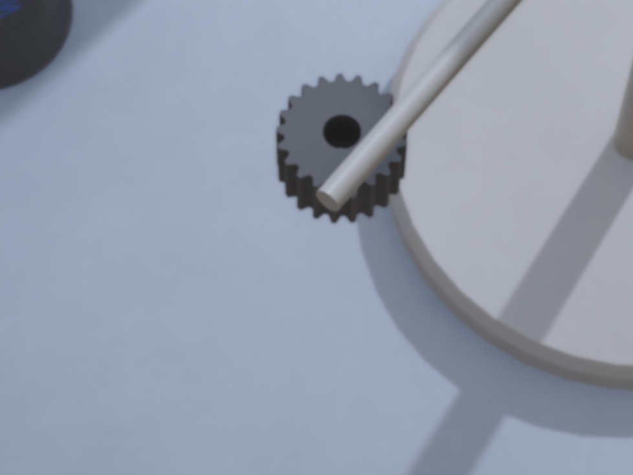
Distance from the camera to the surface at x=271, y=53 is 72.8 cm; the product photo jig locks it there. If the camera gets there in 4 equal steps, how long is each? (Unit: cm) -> 18.2 cm
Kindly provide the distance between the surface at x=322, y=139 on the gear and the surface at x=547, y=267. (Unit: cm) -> roughly 22.1 cm
